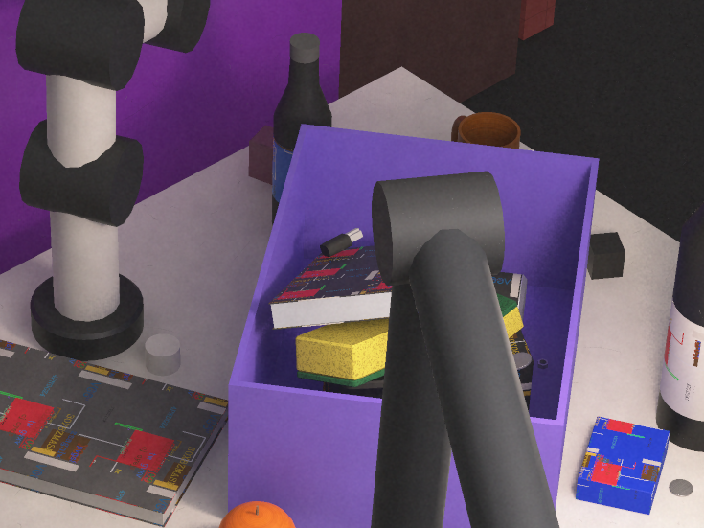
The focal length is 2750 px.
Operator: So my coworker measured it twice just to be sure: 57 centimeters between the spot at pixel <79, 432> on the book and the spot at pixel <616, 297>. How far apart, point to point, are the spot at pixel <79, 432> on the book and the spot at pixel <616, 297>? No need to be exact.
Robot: 57 centimeters
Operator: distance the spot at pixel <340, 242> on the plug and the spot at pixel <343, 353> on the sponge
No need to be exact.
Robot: 23 centimeters
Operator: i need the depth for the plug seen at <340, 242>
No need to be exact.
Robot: 262 centimeters
